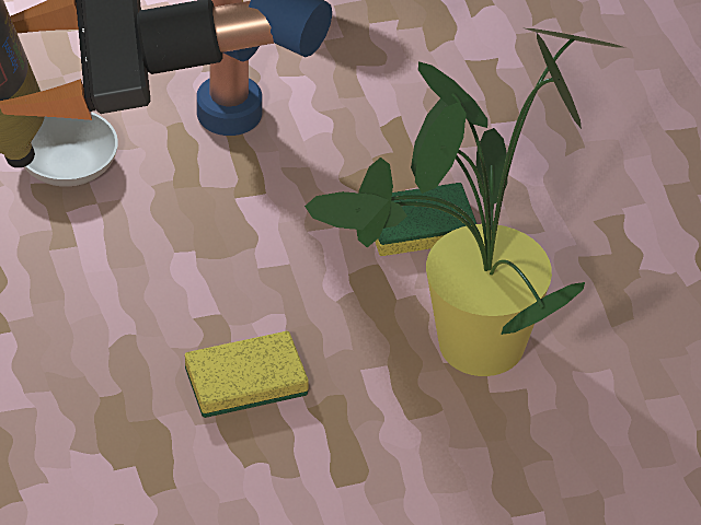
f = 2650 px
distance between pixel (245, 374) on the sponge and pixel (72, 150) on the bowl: 0.4 m
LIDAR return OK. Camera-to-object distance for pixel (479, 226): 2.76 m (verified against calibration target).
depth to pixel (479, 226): 2.76 m
